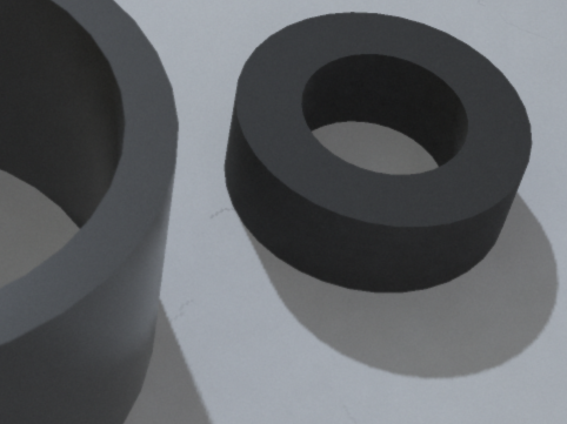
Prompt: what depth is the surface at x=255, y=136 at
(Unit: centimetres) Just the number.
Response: 24.7

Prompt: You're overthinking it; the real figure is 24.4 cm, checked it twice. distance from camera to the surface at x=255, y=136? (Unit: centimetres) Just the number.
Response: 24.4

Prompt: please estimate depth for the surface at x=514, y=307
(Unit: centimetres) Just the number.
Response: 25.1

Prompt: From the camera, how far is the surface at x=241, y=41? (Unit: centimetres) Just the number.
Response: 28.8

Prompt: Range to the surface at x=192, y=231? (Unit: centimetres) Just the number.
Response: 25.2

